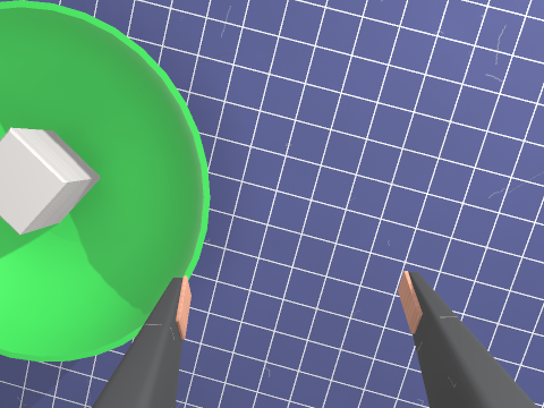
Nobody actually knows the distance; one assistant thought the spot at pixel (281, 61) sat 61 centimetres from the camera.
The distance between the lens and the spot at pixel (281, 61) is 23 centimetres.
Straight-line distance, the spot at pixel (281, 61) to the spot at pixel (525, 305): 20 centimetres.
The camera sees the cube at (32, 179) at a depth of 20 centimetres.
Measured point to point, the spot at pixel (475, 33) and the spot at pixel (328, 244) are 14 centimetres apart.
